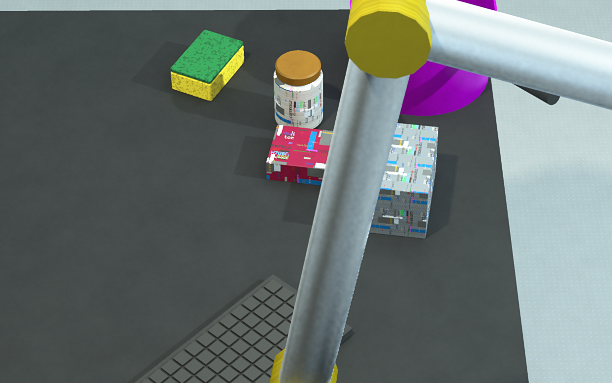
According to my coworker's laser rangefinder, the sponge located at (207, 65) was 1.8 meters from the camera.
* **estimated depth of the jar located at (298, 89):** 1.71 meters.
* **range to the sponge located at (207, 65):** 1.8 meters.
